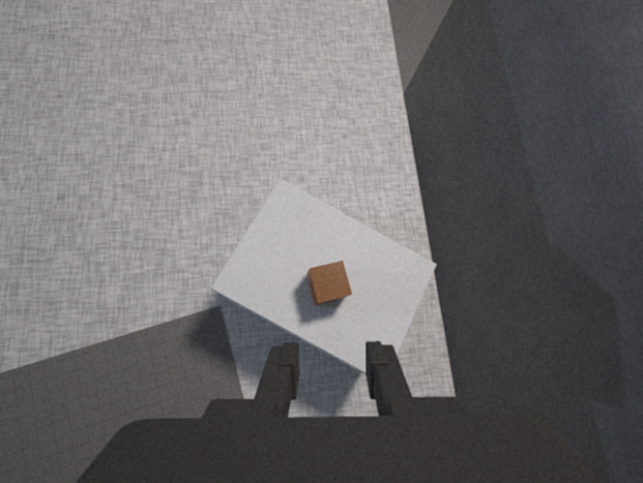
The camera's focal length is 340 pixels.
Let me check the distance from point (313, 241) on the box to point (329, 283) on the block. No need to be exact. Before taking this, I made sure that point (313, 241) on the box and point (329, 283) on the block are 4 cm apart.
4 cm
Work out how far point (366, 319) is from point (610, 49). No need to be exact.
39 cm
